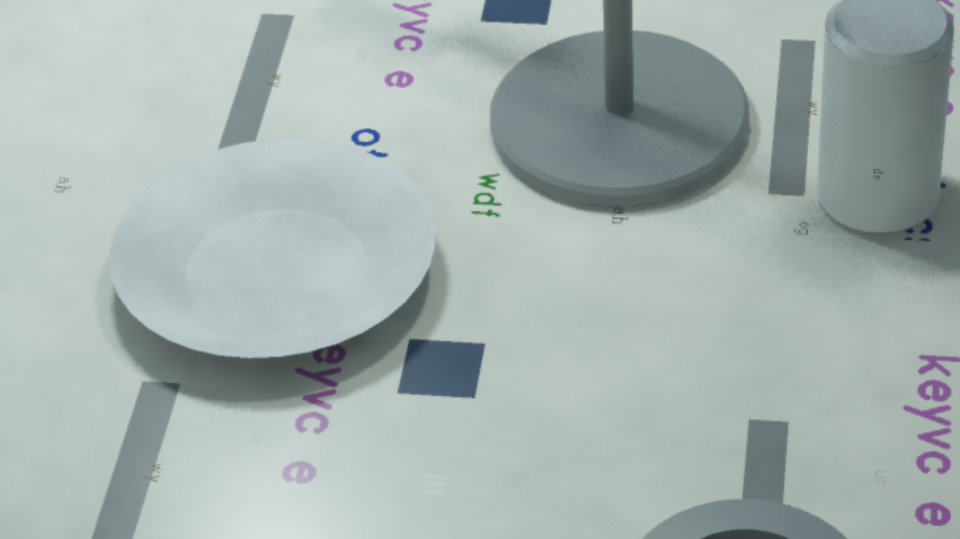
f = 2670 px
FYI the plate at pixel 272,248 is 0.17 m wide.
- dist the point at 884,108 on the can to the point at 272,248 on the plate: 0.33 m
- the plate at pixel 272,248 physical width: 0.17 m
